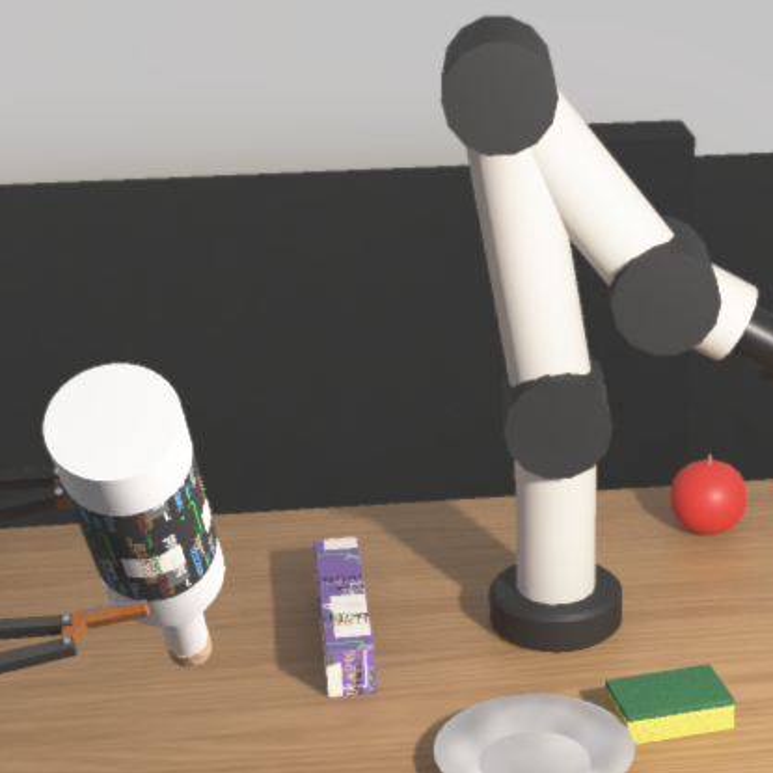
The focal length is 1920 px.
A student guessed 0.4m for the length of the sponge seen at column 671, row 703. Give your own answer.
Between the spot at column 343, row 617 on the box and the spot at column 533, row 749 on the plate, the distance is 0.21m.
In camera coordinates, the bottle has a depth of 1.07m.
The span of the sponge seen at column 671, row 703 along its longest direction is 0.09m.
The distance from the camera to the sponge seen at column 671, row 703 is 1.47m.
